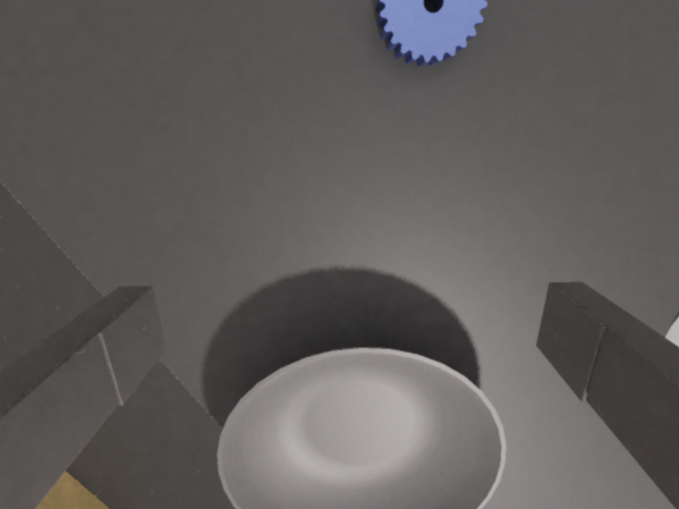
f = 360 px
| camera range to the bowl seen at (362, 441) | 27.6 cm |
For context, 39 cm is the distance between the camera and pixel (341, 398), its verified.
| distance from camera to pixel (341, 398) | 39 cm |
